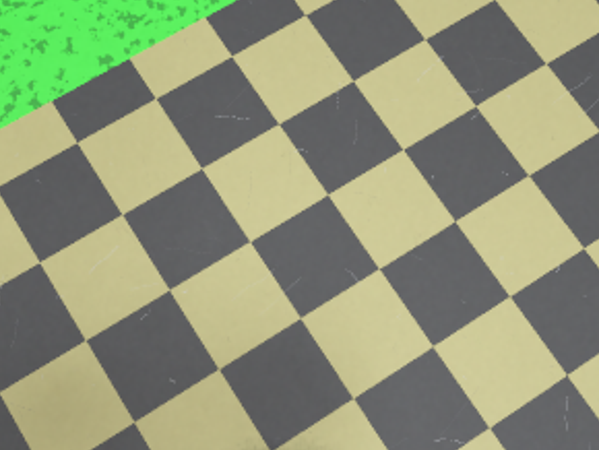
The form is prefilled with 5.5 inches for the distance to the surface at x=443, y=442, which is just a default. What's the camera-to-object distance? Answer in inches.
10.3 inches.
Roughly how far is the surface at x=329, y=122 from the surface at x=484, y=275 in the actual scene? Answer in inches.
3.6 inches.
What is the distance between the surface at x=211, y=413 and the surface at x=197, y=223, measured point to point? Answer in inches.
3 inches.
